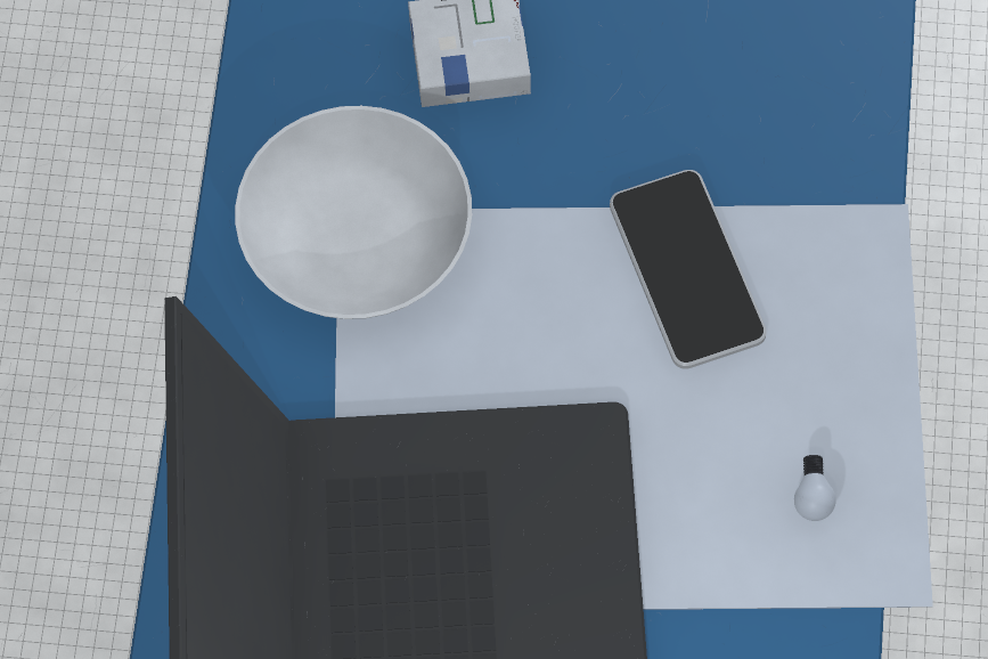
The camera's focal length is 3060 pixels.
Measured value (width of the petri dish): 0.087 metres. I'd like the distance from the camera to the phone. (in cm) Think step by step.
Real span ~ 6.9 cm
Edges: (643, 287), (731, 250)
Span in the image = sqrt((731 - 643)**2 + (287 - 250)**2) = 95 px
Depth = focal length * real span / span in the image = 3060 * 6.9 / 95 = 222.3 cm
